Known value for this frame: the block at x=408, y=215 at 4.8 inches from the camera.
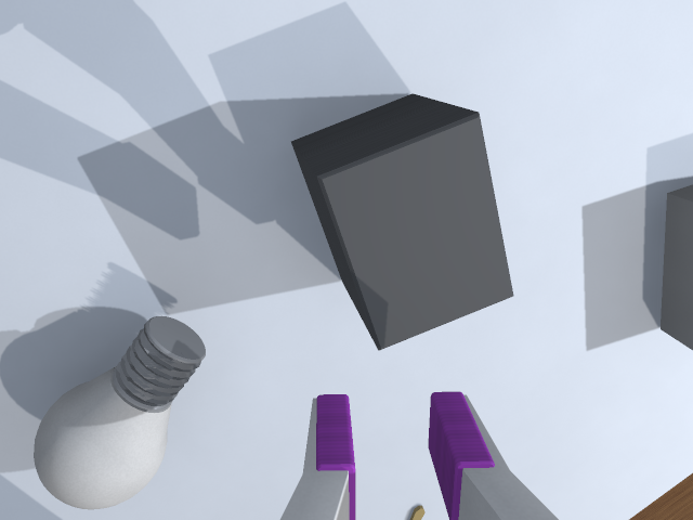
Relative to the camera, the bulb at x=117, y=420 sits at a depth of 5.5 inches.
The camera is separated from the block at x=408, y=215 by 4.8 inches.
